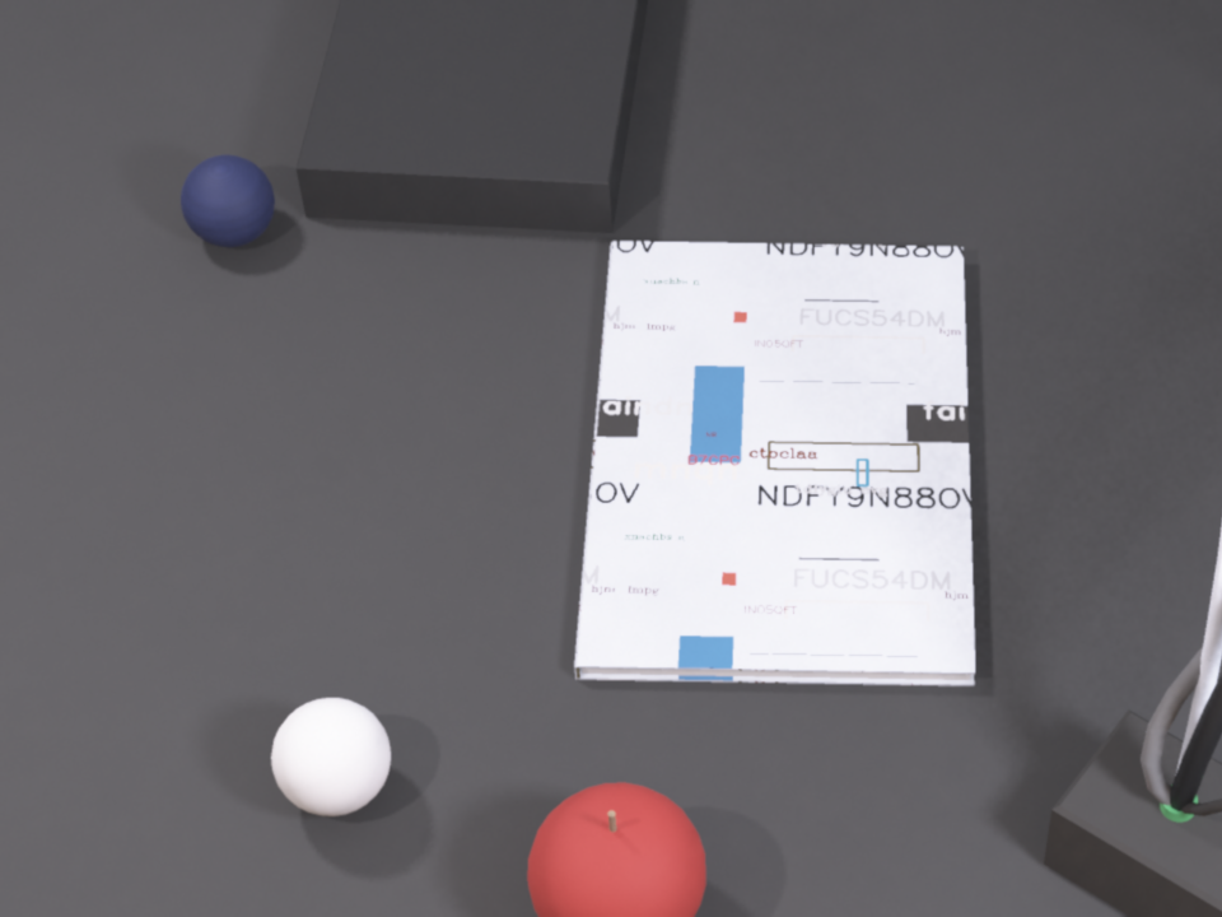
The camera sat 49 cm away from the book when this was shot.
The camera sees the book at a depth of 49 cm.
